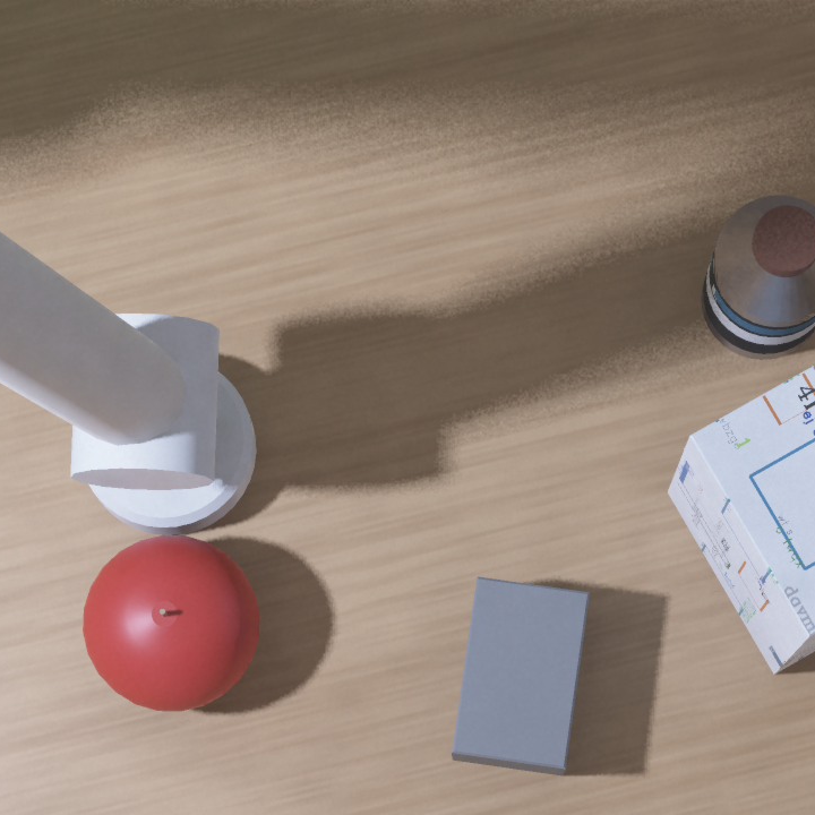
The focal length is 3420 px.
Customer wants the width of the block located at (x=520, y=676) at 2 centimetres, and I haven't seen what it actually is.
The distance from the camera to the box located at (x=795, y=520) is 146 centimetres.
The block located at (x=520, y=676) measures 5 centimetres across.
